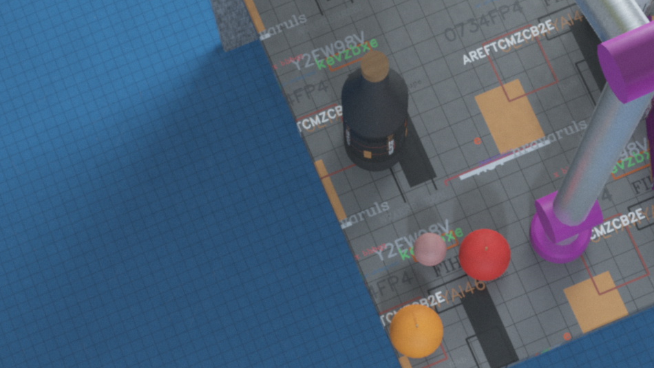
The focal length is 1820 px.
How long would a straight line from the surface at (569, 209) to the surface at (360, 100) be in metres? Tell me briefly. Looks like 0.26 m.
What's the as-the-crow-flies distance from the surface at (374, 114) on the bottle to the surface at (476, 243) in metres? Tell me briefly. roughly 0.22 m
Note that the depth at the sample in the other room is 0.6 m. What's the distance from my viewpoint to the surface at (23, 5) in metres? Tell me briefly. Depth: 3.06 m.
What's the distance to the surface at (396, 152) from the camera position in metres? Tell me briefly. Close to 2.17 m.
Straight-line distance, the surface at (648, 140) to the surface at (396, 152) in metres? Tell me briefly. That's roughly 0.31 m.
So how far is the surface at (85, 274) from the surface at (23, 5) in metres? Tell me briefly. They're about 0.48 m apart.
